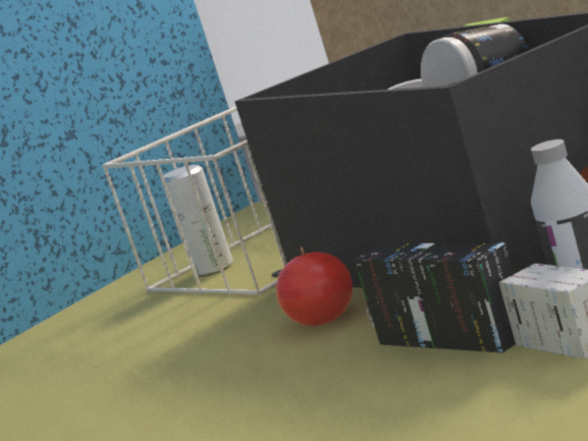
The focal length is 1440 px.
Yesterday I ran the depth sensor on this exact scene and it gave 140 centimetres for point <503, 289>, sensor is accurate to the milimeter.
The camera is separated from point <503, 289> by 140 centimetres.
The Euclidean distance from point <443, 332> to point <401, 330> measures 6 centimetres.
